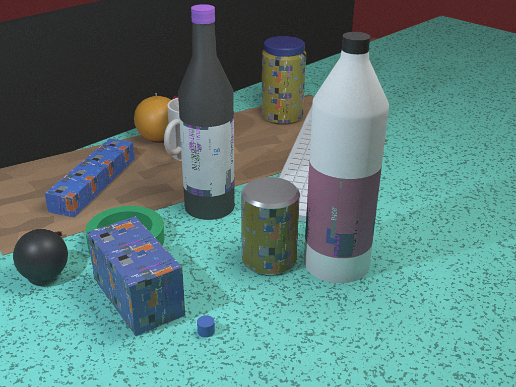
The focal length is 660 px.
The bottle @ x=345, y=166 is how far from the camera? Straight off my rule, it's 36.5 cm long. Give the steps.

Actual size = 36.5 cm (as stated)
Opposite edges: (329, 281), (359, 32)
Size in pixels = sqrt((359 - 329)^2 + (281 - 32)^2) = 251 px
Distance from the camera = focal length * actual size / size in pixels = 660 * 36.5 / 251 = 96.0 cm
